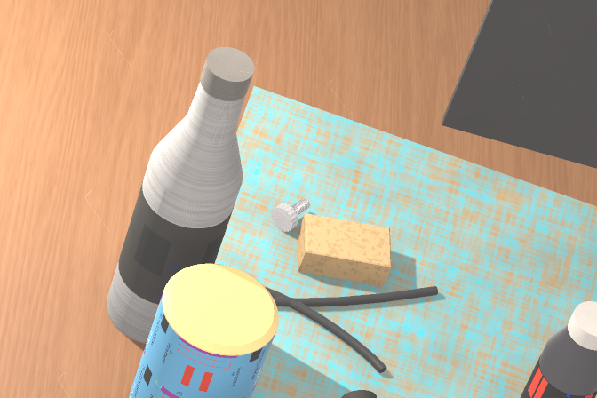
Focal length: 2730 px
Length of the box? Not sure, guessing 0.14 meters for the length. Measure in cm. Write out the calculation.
Distance ≈ 187.3 cm
Opposite edges: (298, 241), (390, 257)
Apparent span = √((390 − 298)² + (257 − 241)²) = 93 px
Physical span = distance × apparent span ÷ focal length = 187.3 × 93 ÷ 2730 = 6.4 cm
